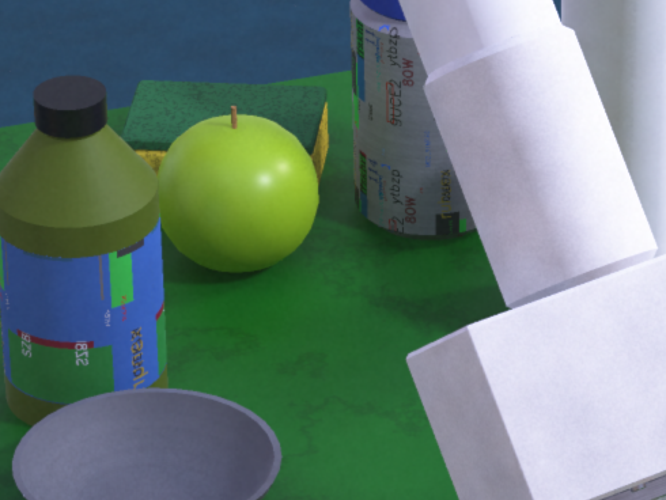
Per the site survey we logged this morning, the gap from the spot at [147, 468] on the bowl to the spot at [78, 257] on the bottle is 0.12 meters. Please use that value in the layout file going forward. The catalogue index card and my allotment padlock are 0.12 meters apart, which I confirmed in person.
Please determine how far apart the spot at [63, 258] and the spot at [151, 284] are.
Approximately 0.06 meters.
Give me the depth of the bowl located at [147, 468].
Approximately 2.57 meters.
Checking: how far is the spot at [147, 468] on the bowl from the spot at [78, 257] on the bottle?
0.12 meters.
